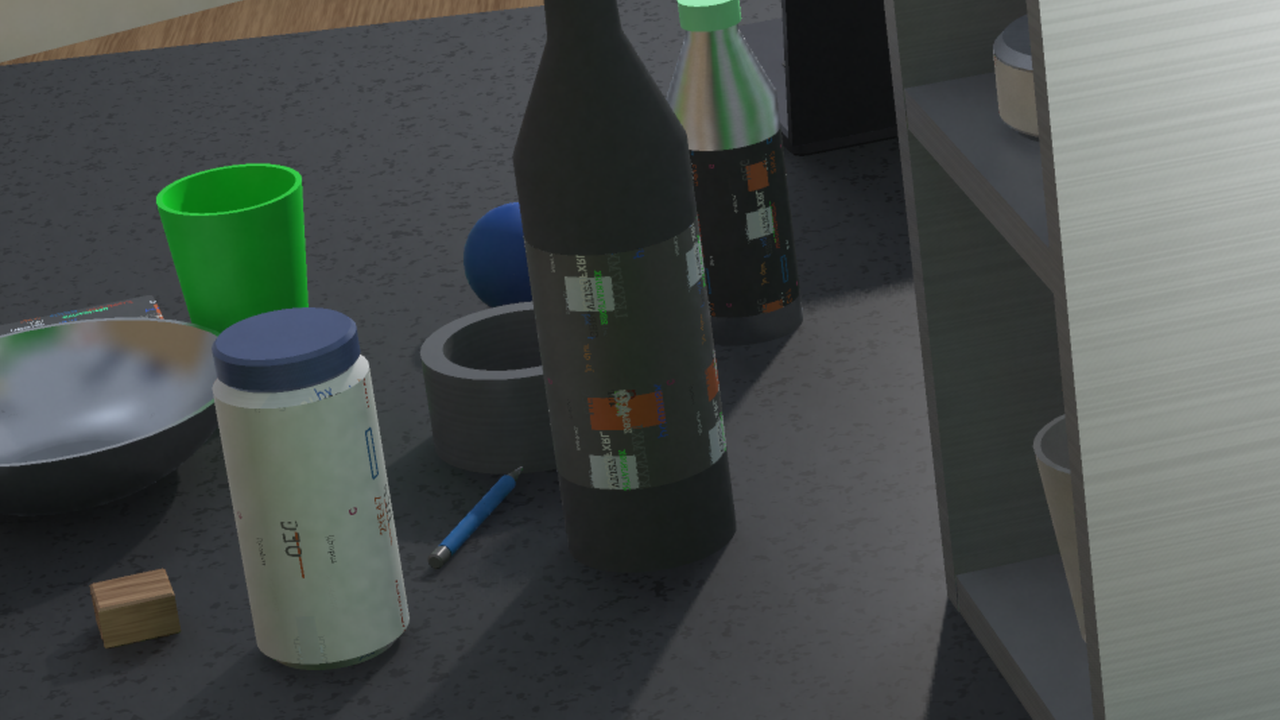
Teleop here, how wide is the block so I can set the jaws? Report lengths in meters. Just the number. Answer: 0.03
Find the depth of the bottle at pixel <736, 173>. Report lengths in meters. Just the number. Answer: 2.06
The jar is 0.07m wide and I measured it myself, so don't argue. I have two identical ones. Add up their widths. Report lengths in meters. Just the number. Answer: 0.14
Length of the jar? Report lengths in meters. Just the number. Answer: 0.17
